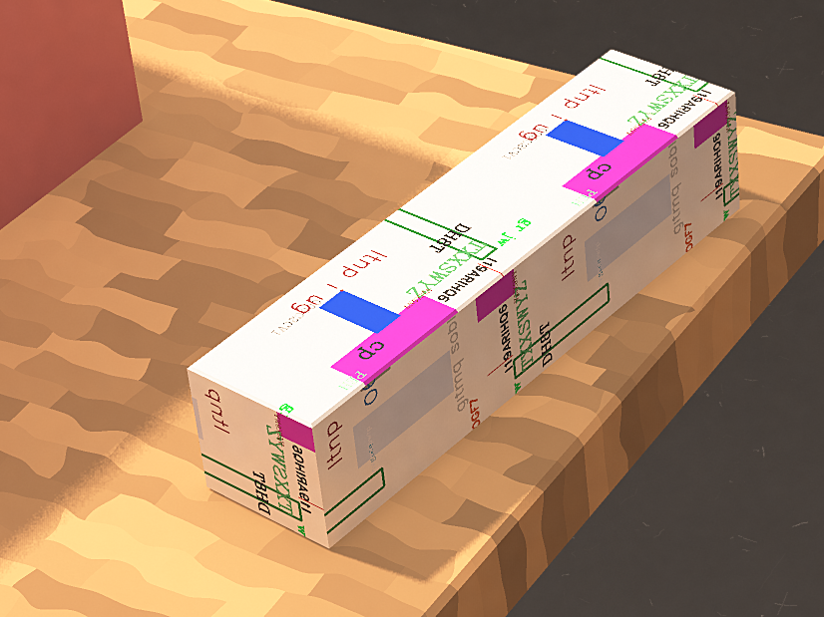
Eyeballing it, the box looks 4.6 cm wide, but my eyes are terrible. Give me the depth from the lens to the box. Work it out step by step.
Actual size ≈ 6.1 cm
Edge pixels: (402, 207), (540, 372)
Size in the image = sqrt((540 - 402)^2 + (372 - 207)^2) = 215 px
Focal length ≈ 3070 px
Distance = focal length * actual size / size in the image = 3070 * 6.1 / 215 = 87.1 cm
